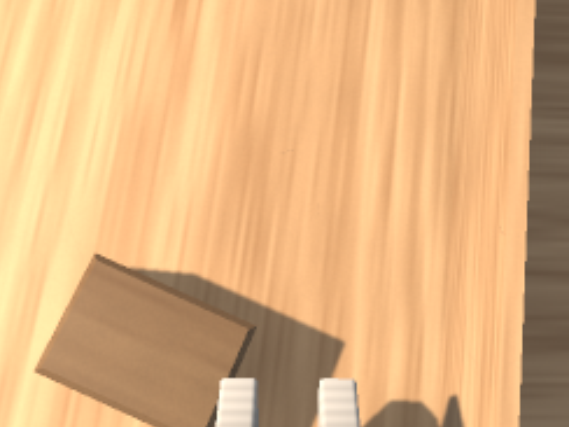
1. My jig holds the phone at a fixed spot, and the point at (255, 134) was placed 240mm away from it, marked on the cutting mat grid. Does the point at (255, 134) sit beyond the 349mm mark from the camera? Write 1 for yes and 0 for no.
0
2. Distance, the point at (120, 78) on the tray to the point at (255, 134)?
44mm
